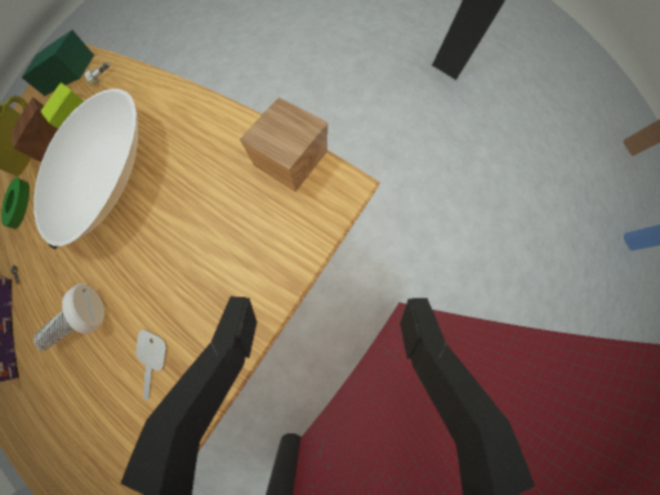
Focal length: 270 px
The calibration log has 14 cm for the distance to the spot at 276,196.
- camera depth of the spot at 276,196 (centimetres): 14
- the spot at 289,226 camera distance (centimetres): 13.8
